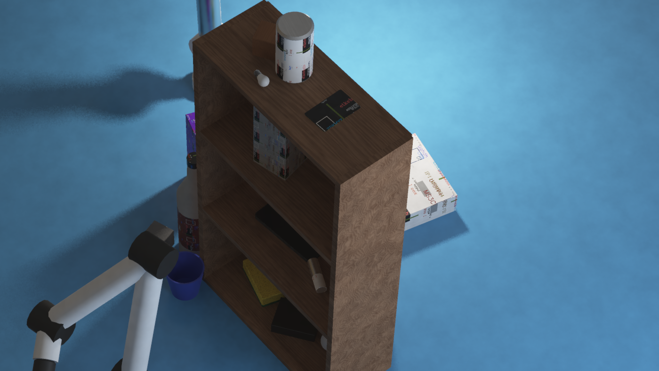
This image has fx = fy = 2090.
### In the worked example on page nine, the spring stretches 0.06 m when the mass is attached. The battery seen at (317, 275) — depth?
approx. 3.97 m

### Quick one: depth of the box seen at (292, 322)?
approx. 4.18 m

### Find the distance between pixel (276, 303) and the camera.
approx. 4.24 m

